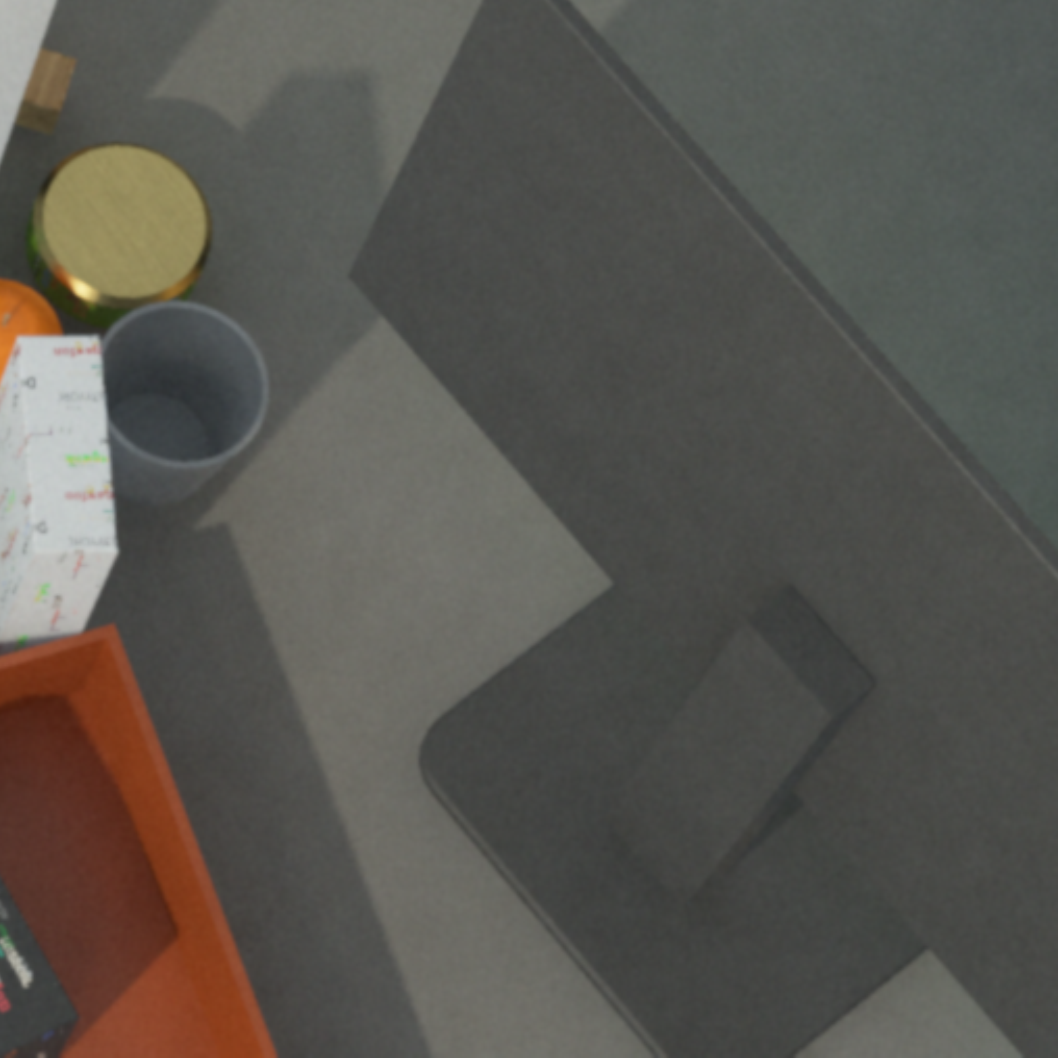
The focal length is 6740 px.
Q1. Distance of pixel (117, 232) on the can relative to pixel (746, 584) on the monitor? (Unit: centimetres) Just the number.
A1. 40

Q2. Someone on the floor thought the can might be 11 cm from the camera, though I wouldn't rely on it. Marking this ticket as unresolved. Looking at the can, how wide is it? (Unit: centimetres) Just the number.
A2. 9

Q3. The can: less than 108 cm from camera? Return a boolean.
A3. false

